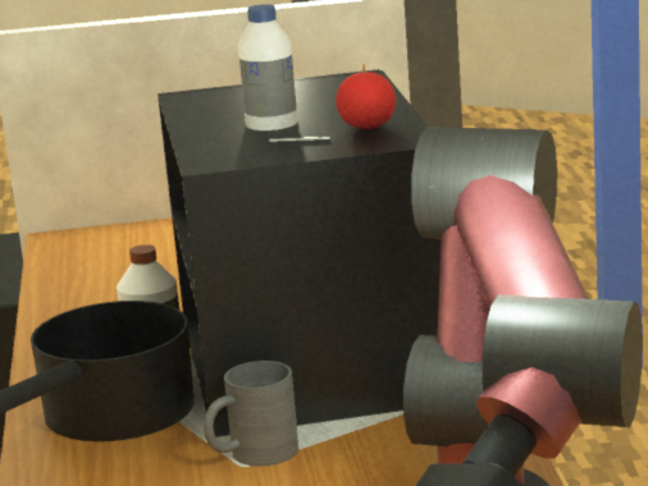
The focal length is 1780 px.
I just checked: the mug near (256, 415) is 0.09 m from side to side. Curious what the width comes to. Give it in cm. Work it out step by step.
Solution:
Real span ≈ 9.0 cm (from the question)
So the width is 9.0 cm.
